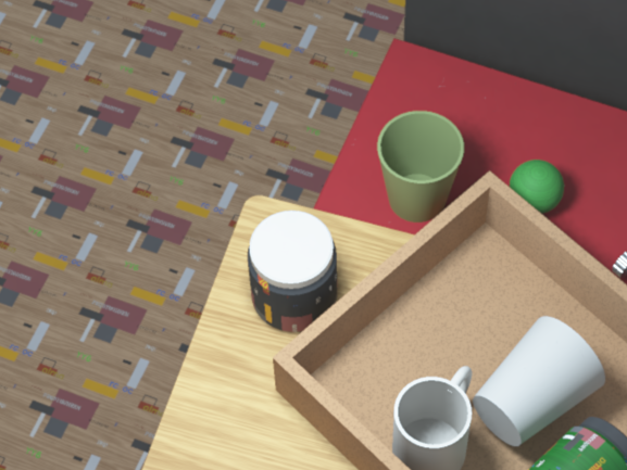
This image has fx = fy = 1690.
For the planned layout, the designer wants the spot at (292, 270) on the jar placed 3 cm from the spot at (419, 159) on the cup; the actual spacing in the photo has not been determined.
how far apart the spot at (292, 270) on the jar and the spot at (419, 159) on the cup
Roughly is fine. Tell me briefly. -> About 23 cm.
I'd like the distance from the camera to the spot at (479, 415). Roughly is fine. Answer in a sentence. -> That's 163 cm.
